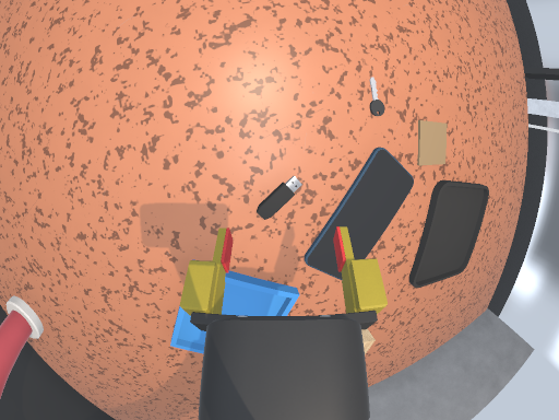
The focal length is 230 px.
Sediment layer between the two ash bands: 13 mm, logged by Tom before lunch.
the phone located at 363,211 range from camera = 250 mm
